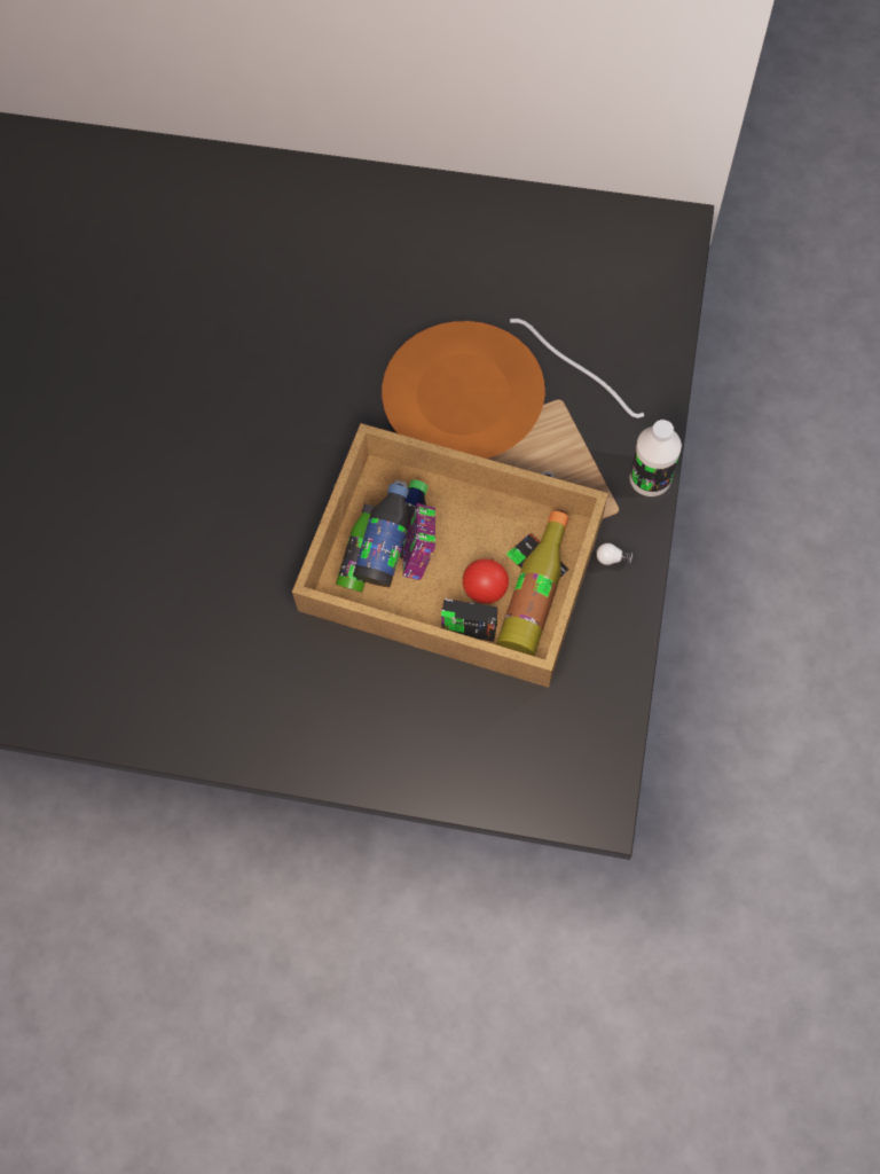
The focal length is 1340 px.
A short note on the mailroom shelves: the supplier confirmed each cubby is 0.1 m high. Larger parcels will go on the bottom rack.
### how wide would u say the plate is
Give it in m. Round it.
0.3 m.

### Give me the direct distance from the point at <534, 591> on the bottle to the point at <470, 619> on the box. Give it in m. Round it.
0.1 m.

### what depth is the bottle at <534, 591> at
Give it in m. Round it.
2 m.

